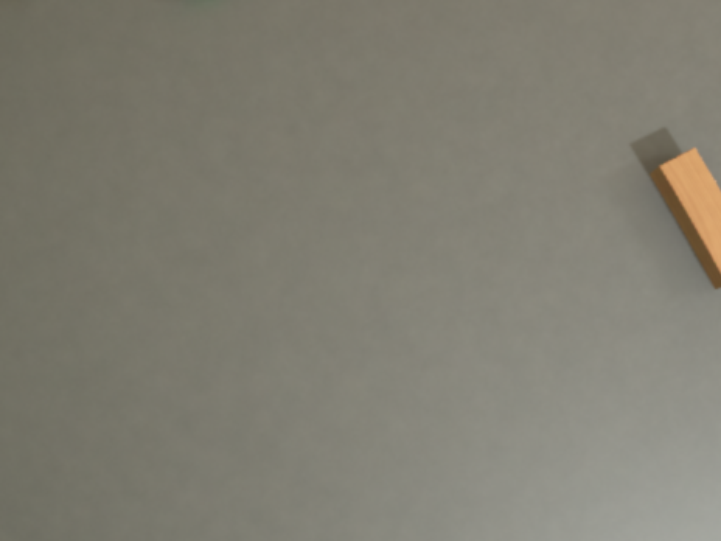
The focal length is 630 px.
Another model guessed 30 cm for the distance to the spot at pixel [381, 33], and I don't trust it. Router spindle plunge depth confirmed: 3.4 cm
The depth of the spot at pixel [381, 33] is 36.1 cm.
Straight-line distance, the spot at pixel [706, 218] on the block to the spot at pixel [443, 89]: 16.8 cm.
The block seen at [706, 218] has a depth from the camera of 31.7 cm.
